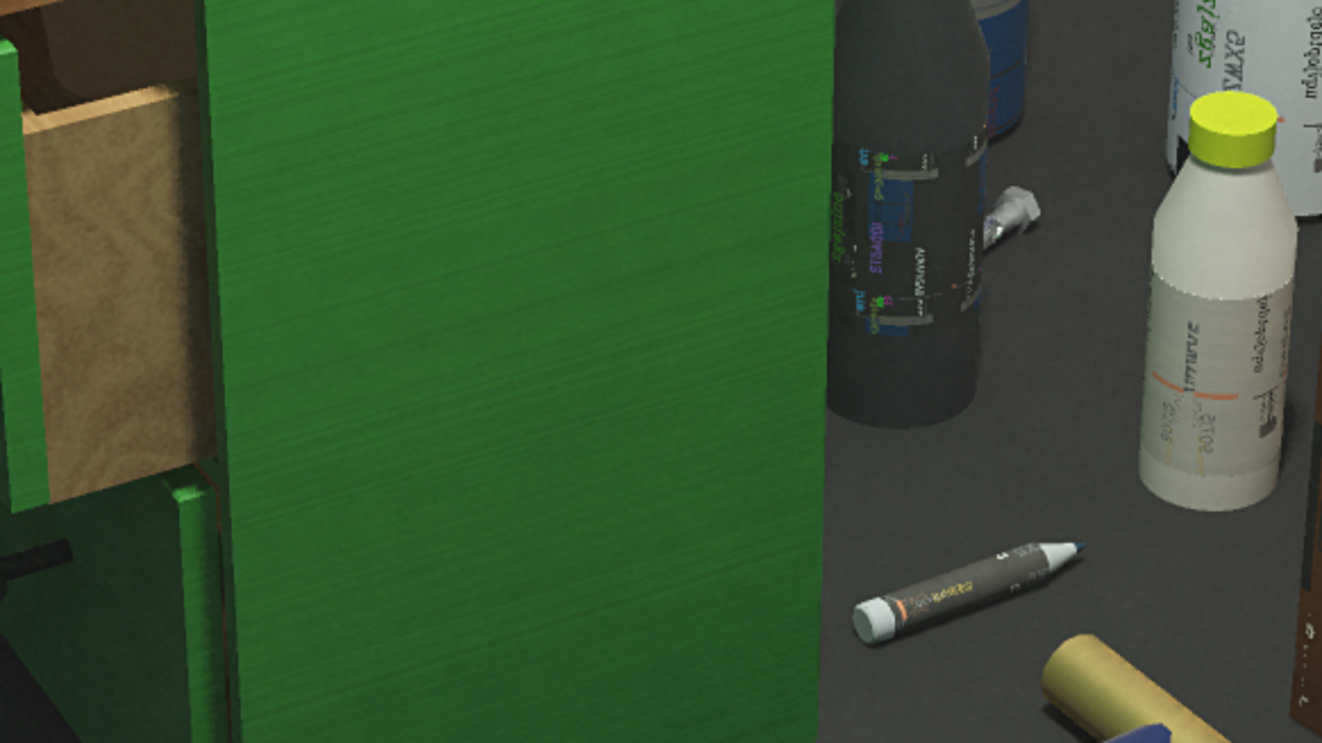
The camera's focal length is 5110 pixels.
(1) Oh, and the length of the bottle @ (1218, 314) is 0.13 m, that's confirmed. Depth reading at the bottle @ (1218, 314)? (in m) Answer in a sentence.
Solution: The depth is 1.49 m.
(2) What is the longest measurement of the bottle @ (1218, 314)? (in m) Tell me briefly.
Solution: Using the given value, 0.13 m.
